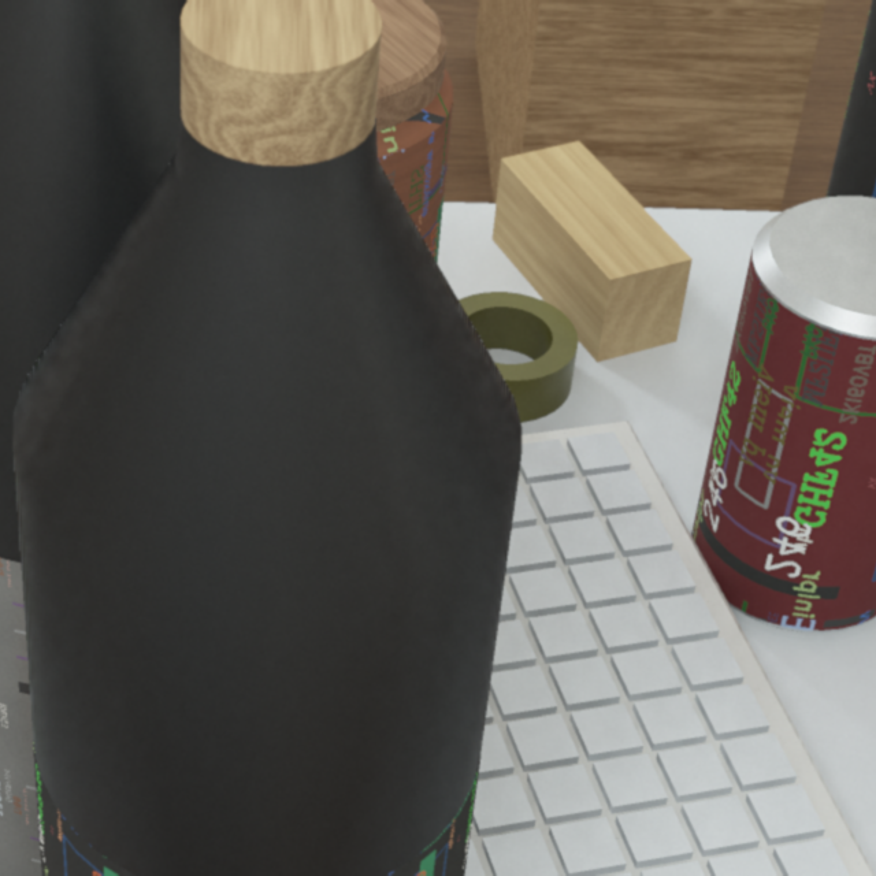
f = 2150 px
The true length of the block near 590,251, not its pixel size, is 91 mm.
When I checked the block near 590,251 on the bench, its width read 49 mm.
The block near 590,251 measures 49 mm across.
